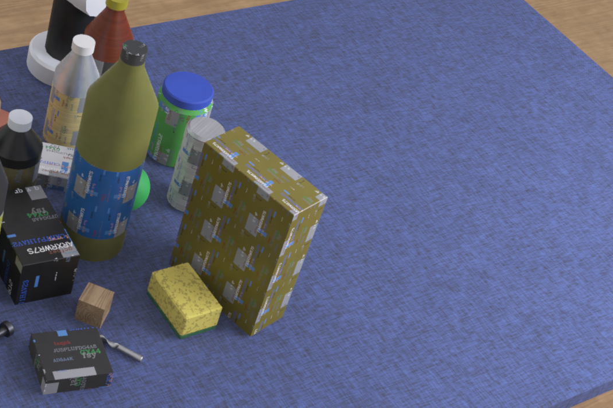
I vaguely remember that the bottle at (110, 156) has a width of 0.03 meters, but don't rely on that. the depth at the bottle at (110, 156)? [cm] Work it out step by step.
Real span: about 8.6 cm
Edge pixels: (76, 141), (144, 158)
Span in the image = sqrt((144 - 76)^2 + (158 - 141)^2) = 70 px
Focal length: about 1390 px
Distance from the camera = focal length * real span / span in the image = 1390 * 8.6 / 70 = 170.8 cm
